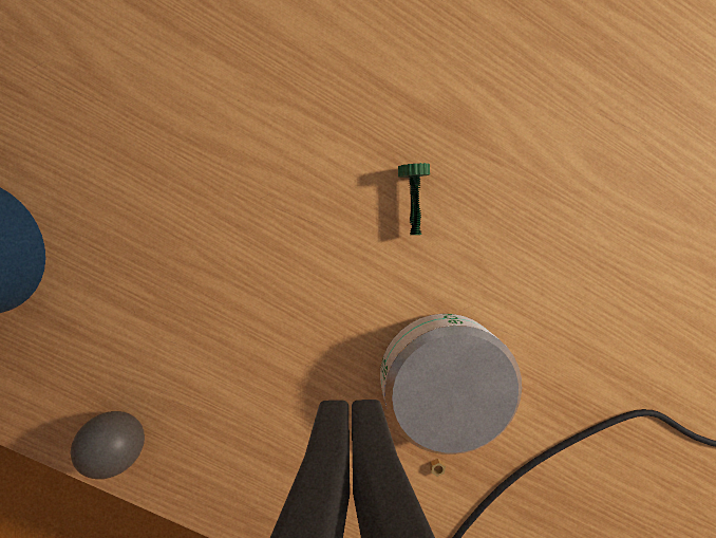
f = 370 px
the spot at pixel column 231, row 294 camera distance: 242 mm.
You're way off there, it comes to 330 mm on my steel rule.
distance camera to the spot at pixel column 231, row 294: 330 mm.
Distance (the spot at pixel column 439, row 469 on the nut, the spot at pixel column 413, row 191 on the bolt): 271 mm.
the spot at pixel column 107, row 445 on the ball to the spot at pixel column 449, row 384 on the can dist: 284 mm.
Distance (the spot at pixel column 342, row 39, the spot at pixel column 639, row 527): 558 mm.
